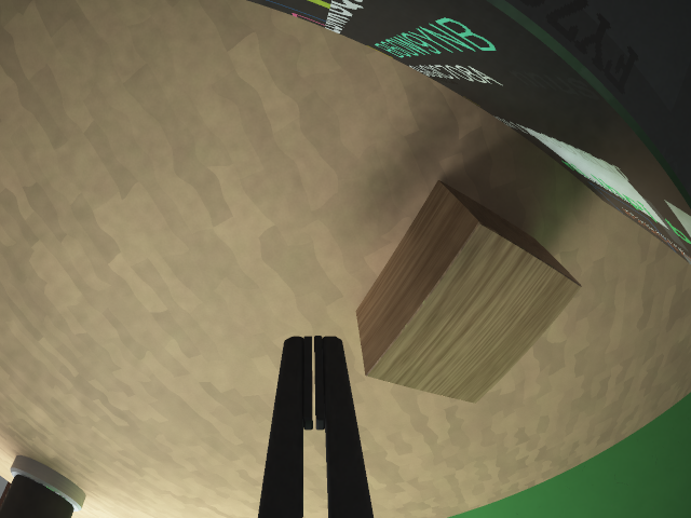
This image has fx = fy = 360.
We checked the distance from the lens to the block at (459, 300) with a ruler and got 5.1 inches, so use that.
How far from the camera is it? 5.1 inches
